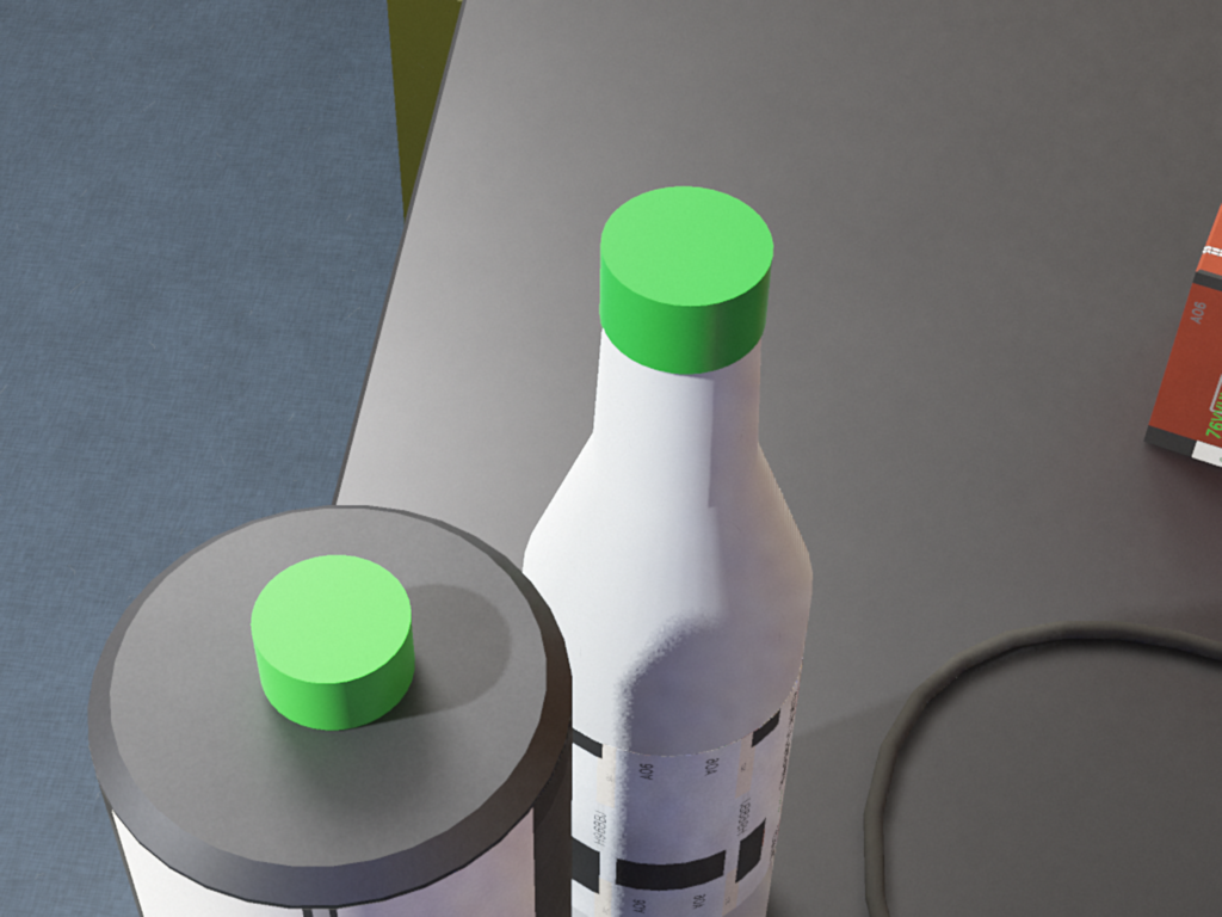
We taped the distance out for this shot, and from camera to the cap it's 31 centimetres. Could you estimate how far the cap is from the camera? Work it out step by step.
Depth = 31.0 cm (from the question)
So the depth is 31.0 cm.
